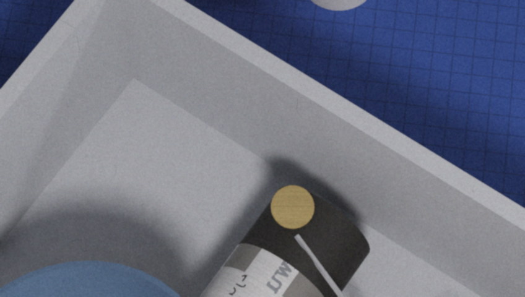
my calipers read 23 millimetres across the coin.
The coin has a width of 23 millimetres.
